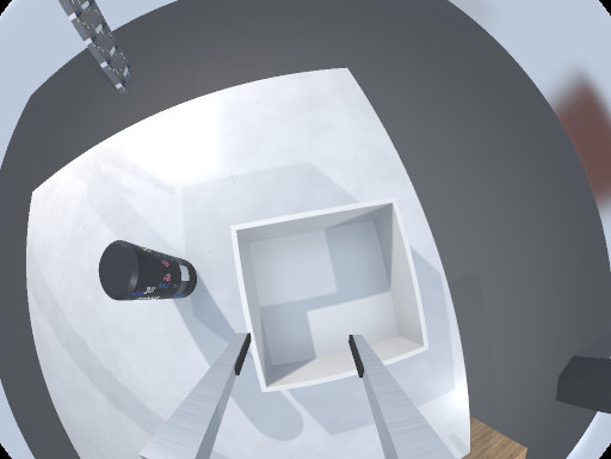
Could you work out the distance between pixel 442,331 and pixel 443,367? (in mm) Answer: 59 mm
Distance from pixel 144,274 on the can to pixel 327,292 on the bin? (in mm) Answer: 206 mm
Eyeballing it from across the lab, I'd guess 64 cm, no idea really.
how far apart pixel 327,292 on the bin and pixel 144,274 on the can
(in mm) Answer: 206 mm
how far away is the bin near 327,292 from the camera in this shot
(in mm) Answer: 281 mm
